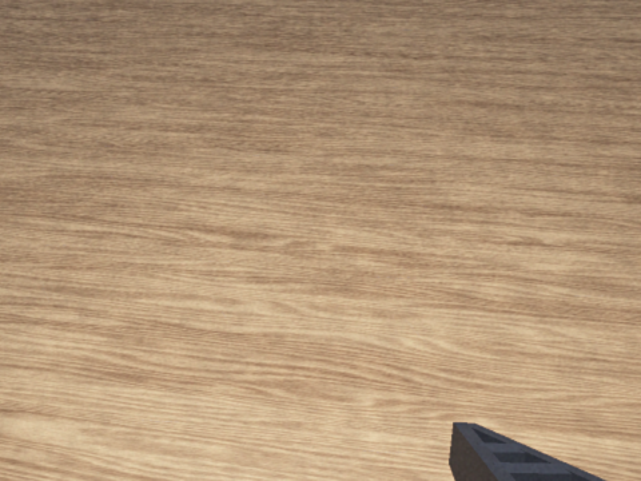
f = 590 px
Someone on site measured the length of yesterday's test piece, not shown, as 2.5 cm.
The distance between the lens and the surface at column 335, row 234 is 138 cm.
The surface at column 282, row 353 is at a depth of 115 cm.
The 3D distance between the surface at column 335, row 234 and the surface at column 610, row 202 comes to 66 cm.
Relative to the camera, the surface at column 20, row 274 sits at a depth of 129 cm.
